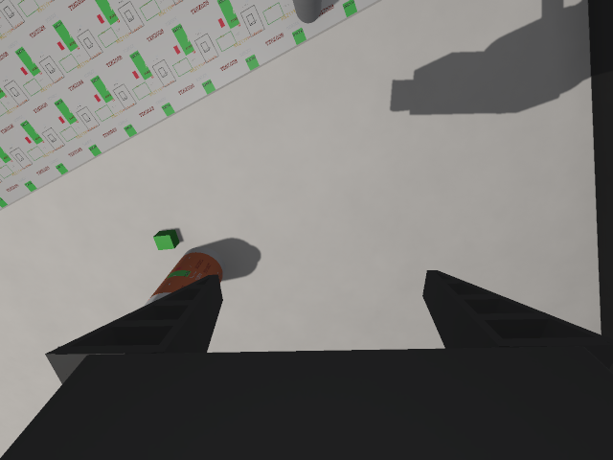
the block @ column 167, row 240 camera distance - 38.6 centimeters
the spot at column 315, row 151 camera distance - 34.7 centimeters
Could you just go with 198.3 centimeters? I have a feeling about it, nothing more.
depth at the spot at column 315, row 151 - 34.7 centimeters
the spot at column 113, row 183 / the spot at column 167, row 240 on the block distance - 9.6 centimeters
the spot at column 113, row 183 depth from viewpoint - 37.2 centimeters
